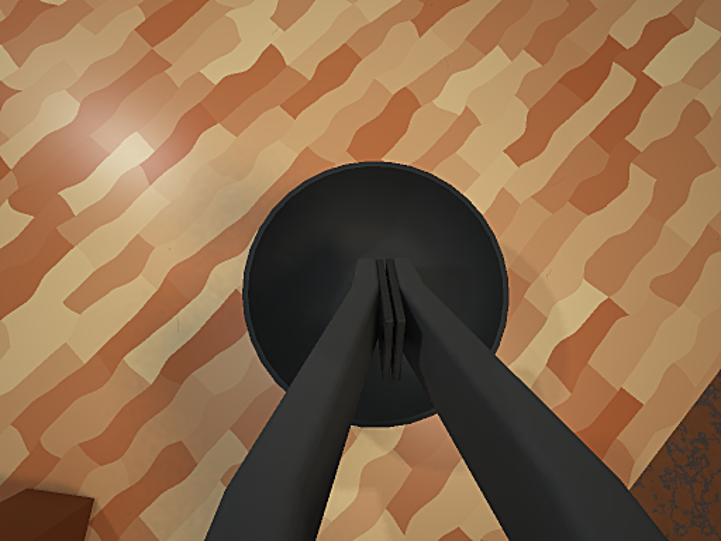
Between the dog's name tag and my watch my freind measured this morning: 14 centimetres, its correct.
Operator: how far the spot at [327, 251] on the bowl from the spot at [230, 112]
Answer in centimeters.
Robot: Measured in 3D, the distance from the spot at [327, 251] on the bowl to the spot at [230, 112] is 12.3 centimetres.
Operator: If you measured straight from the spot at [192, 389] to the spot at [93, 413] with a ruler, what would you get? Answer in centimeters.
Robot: From the spot at [192, 389] to the spot at [93, 413] it is 6 centimetres.
